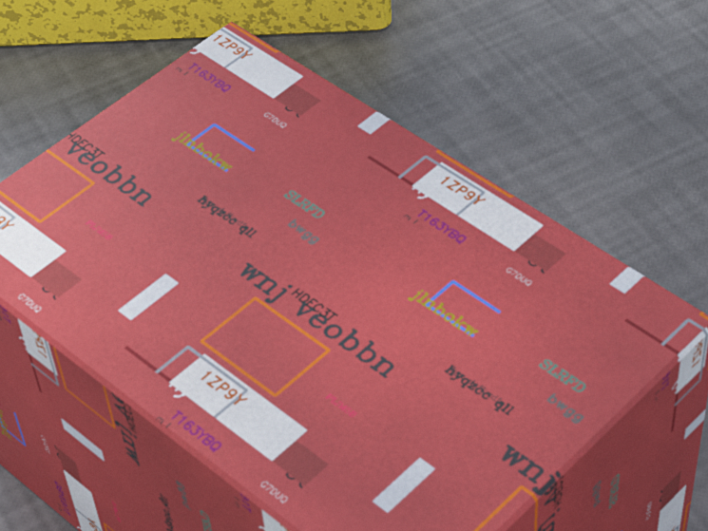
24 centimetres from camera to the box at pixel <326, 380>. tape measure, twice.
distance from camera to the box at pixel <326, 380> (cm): 24
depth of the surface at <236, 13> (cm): 36.4
